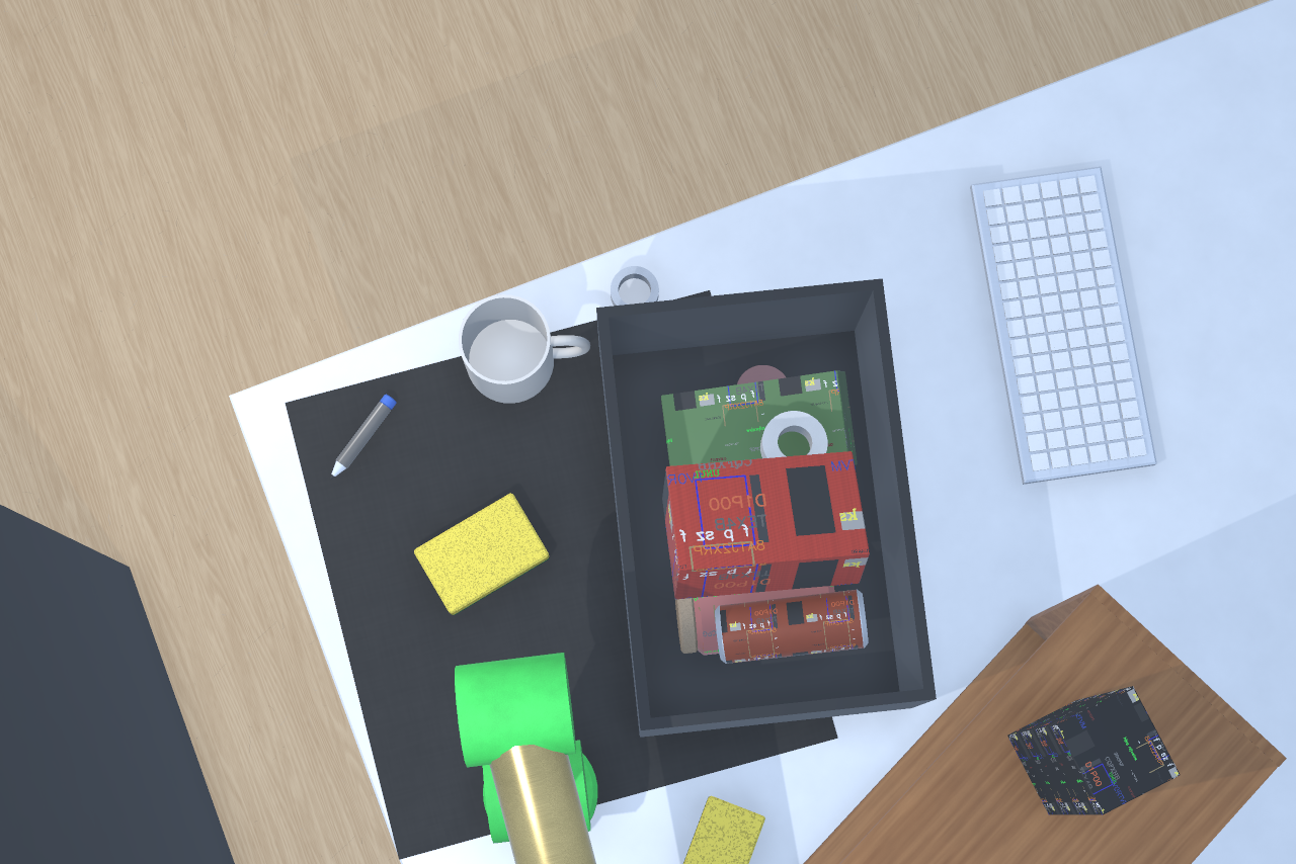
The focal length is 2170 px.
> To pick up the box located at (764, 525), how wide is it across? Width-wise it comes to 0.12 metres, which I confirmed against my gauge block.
The stated value is 0.12 metres.
